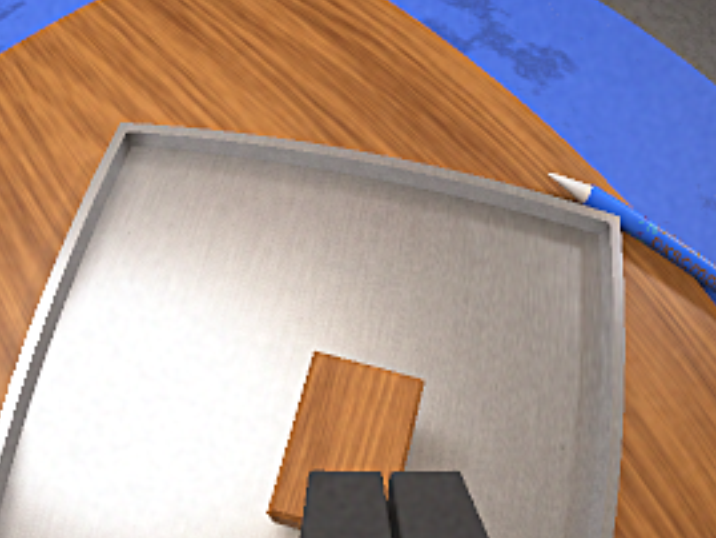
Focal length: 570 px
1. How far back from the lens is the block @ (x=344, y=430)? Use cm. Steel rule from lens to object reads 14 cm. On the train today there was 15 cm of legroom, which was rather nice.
14 centimeters.
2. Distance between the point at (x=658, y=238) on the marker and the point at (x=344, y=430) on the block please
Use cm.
17.2 centimeters.
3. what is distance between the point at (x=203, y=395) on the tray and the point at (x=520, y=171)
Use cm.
16.6 centimeters.
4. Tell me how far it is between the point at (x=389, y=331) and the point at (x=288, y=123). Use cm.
10.8 centimeters.
